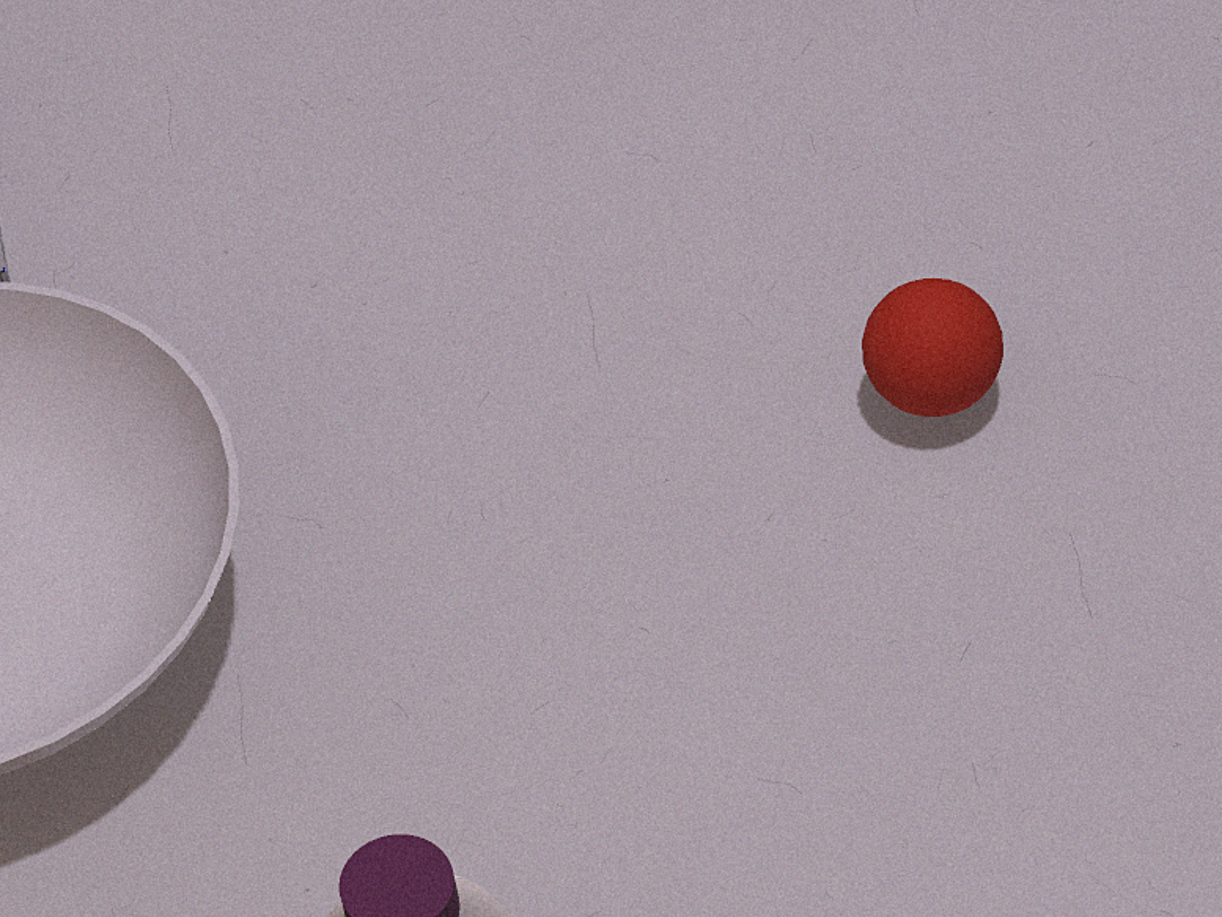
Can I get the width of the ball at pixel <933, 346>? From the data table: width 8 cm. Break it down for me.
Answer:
Physical span = 8.0 cm (given)
So the width is 8.0 cm.
